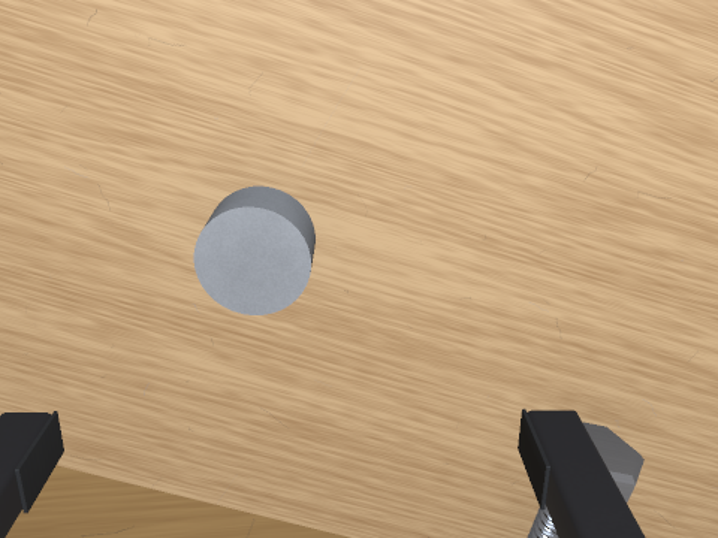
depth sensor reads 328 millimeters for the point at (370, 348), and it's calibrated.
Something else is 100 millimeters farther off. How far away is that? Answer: It works out to 428 millimeters.
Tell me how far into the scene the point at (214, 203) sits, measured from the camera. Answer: 301 millimeters.
